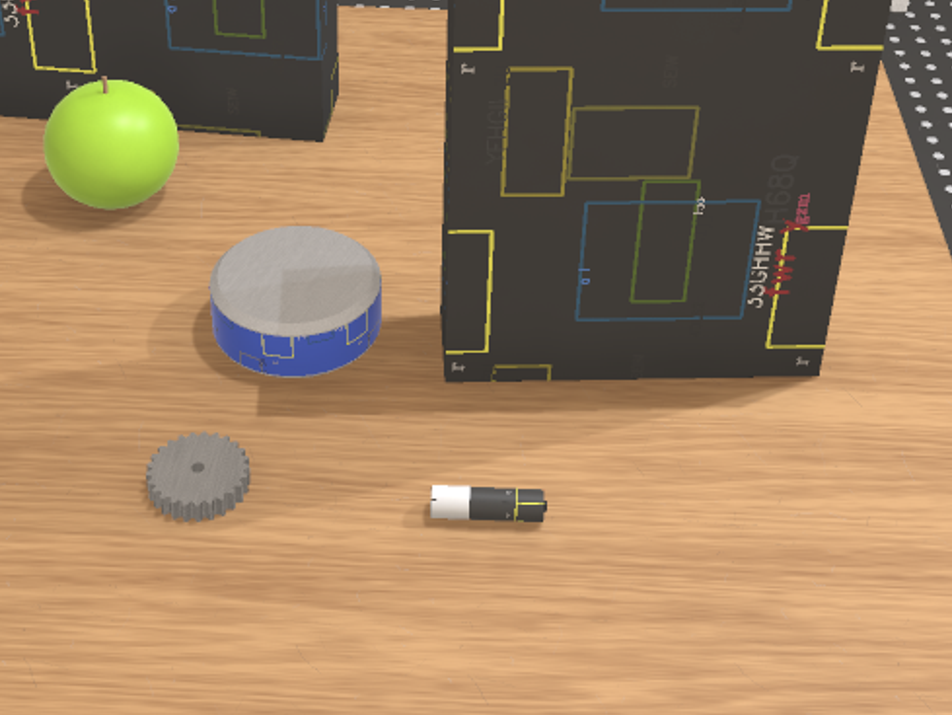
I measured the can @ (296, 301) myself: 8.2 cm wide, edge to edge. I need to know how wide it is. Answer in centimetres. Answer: From what you told me, 8.2 cm.
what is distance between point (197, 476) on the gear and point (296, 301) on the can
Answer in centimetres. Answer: 10.3 cm
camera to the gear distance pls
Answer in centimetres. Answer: Depth: 73.1 cm.
